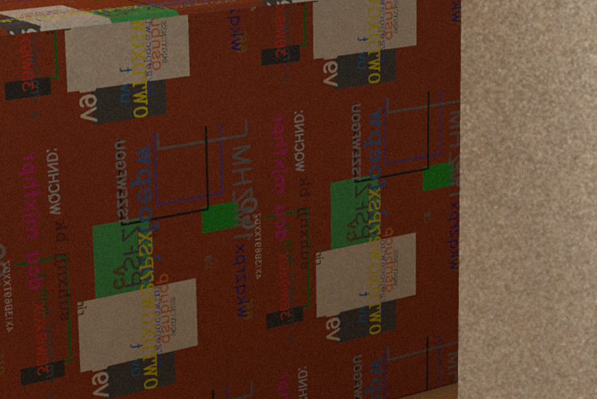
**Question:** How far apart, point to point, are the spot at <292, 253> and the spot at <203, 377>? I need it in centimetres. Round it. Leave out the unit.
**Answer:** 3

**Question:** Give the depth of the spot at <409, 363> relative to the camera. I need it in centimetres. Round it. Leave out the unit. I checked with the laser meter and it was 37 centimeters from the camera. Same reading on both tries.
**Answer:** 37

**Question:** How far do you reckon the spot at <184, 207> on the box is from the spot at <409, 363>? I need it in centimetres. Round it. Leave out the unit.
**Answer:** 7

